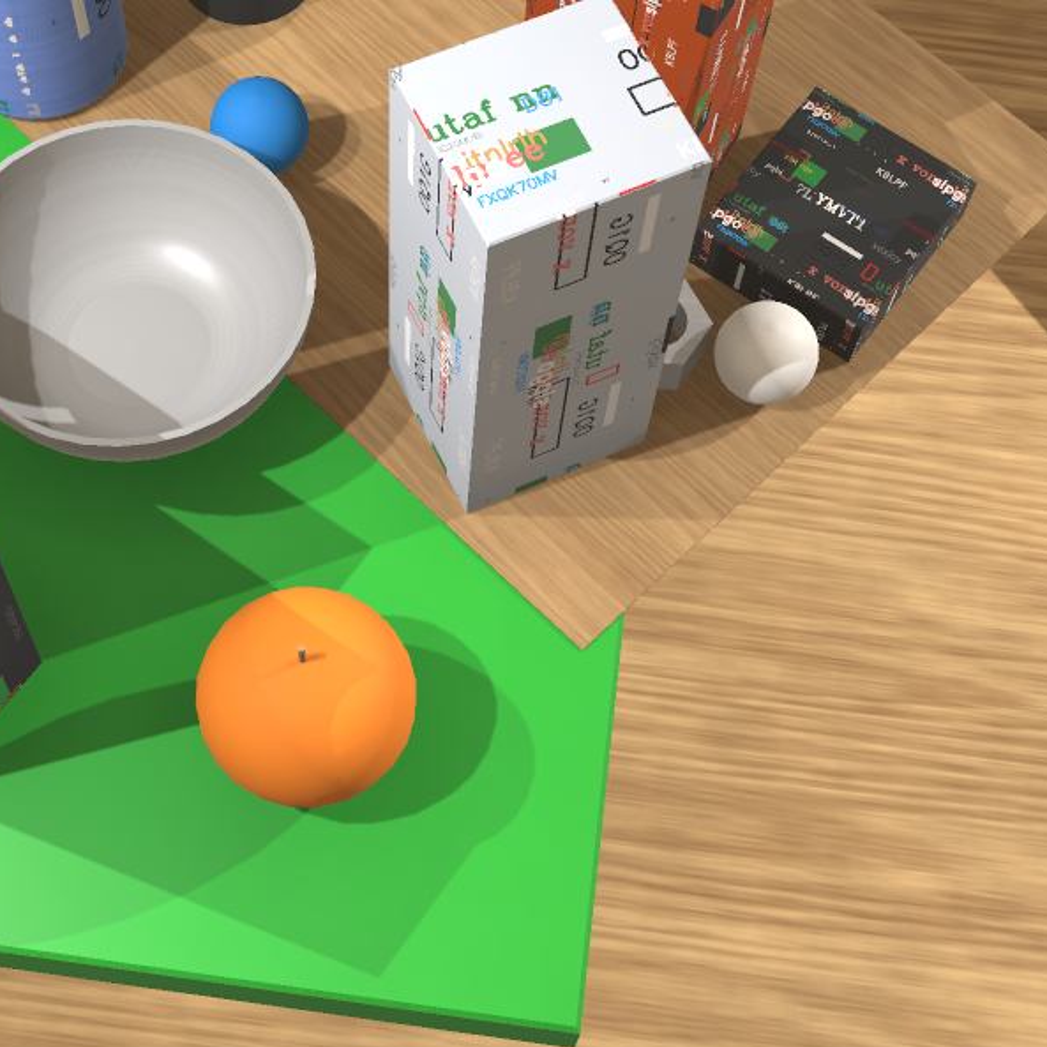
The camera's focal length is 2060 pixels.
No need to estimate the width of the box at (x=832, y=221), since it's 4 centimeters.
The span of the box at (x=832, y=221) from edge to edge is 4 centimeters.
